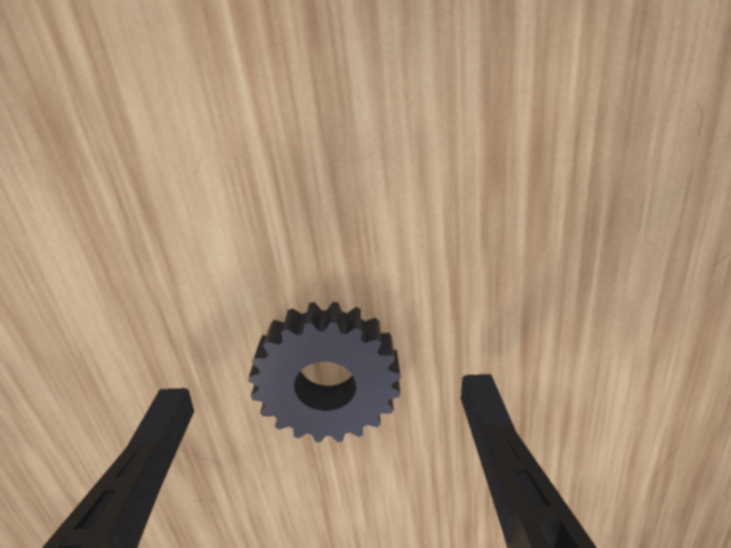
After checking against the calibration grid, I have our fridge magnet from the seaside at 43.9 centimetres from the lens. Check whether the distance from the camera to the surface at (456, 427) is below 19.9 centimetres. yep
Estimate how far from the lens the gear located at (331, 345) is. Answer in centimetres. approximately 10.5 centimetres
